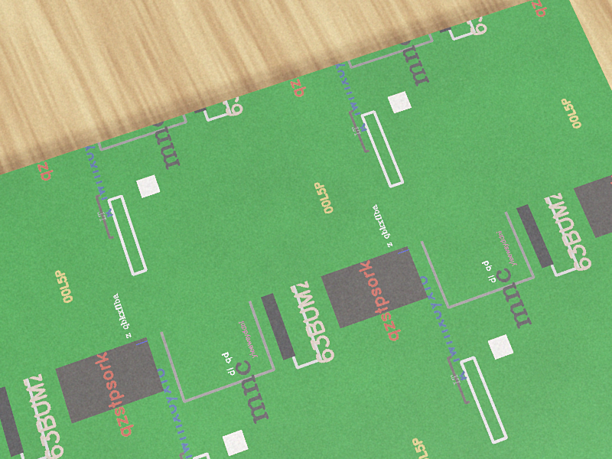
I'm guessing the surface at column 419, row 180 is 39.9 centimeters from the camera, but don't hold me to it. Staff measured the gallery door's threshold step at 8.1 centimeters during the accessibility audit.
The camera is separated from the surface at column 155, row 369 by 37.4 centimeters.
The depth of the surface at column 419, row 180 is 39.3 centimeters.
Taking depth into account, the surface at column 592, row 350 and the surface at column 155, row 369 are 14.2 centimeters apart.
